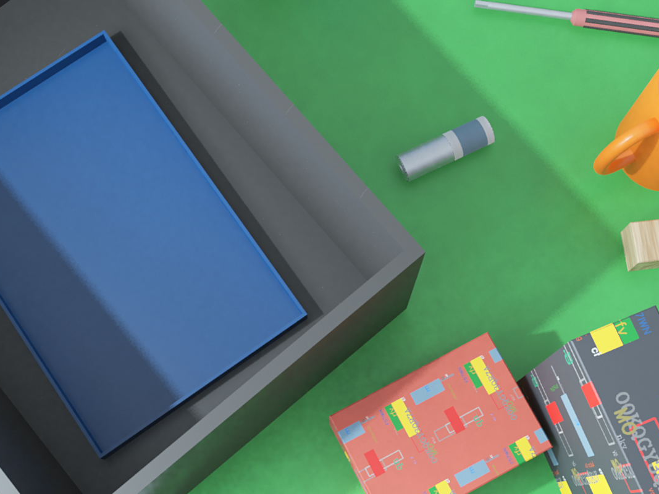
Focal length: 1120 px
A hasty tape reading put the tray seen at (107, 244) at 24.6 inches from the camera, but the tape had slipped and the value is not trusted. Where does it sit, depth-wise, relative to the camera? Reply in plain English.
31.2 inches.
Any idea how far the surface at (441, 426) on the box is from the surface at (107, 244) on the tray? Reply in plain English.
Around 10.7 inches.
